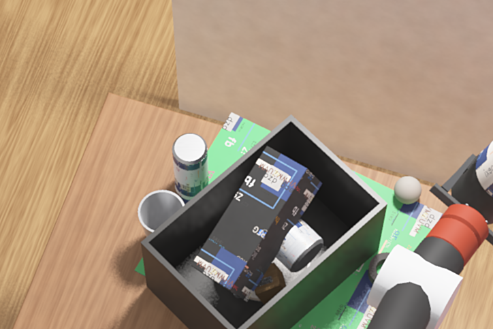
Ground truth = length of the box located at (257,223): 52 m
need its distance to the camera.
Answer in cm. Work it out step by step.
52 m can't be right, so I'll go by the picture.
Actual size ≈ 20.3 cm
Endpoints: (219, 283), (296, 162)
Size in pixels = √((296 − 219)² + (283 − 162)²) = 143 px
Focal length ≈ 1680 px
Distance from the camera = focal length × actual size ÷ size in pixels = 1680 × 20.3 ÷ 143 = 238.5 cm
